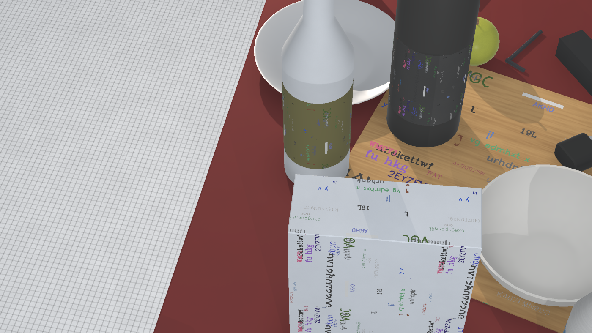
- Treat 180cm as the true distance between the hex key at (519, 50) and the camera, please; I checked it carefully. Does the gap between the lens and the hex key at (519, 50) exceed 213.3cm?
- no
